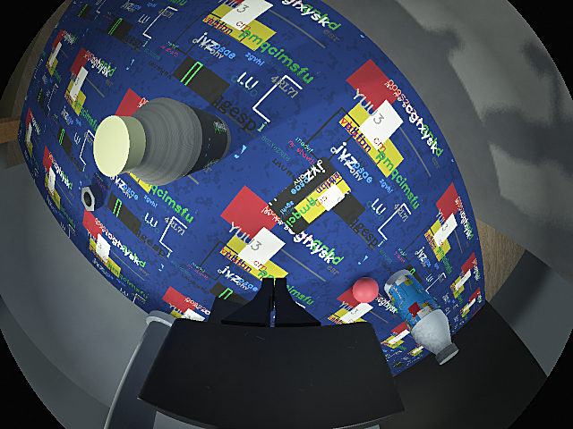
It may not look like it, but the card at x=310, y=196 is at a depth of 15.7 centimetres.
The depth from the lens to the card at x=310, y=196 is 15.7 centimetres.
